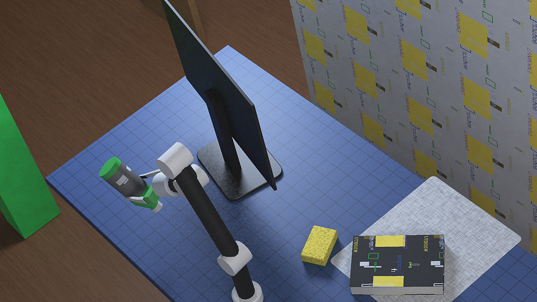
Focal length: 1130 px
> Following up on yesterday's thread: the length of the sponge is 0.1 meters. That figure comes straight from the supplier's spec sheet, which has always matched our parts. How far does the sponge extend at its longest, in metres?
0.1 meters end to end.
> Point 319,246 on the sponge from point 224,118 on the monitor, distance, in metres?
Straight line: 0.4 meters.
